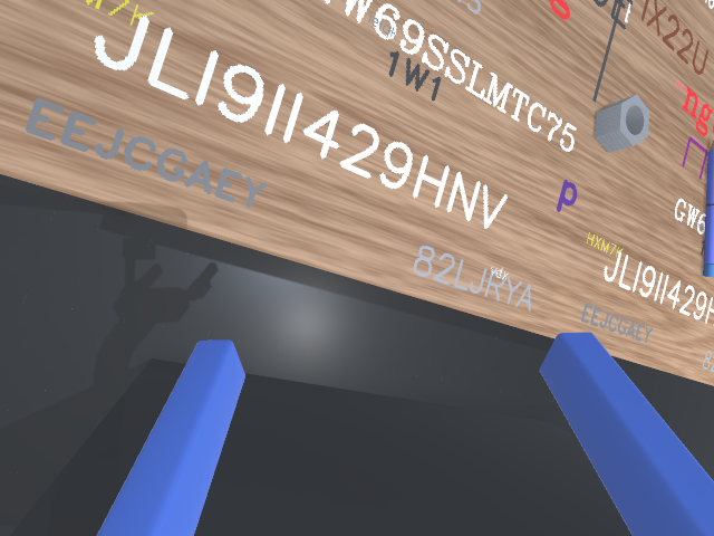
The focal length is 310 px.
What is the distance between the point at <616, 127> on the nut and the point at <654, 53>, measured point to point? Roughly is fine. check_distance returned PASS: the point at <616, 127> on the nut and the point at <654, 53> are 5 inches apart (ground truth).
5 inches.

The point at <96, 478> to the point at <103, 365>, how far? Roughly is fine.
Roughly 23 inches.

